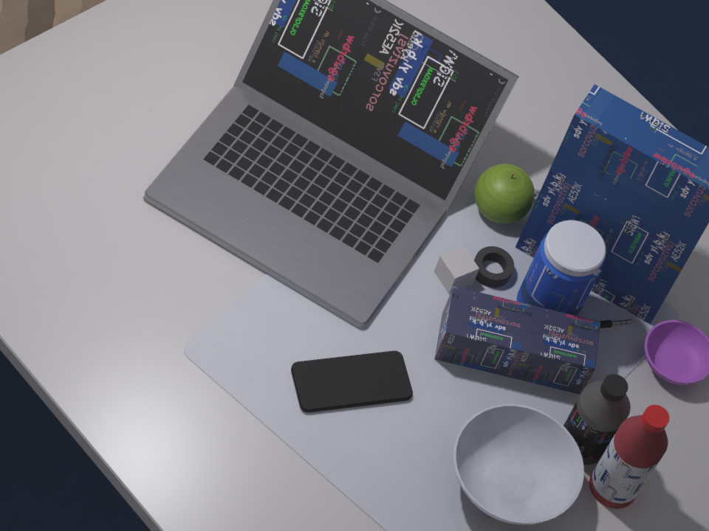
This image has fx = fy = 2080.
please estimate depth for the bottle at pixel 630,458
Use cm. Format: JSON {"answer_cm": 241}
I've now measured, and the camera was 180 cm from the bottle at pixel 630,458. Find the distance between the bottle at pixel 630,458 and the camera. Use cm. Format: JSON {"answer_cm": 180}
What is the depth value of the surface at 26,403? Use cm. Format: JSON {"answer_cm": 247}
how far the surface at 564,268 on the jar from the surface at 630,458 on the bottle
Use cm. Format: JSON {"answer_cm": 19}
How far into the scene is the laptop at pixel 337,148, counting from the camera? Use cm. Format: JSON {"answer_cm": 203}
